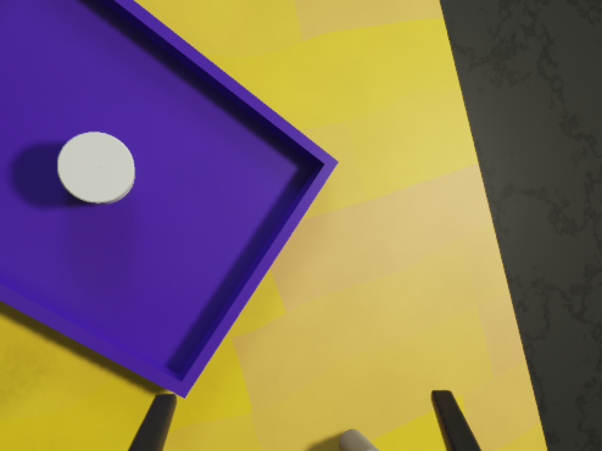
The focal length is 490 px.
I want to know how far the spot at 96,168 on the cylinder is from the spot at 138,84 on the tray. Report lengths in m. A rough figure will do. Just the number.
0.06
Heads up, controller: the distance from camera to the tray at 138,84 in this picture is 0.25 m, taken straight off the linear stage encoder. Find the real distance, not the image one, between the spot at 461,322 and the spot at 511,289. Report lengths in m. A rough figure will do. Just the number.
1.06
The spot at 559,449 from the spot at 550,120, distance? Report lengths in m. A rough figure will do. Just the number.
0.91
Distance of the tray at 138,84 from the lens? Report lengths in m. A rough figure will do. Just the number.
0.25
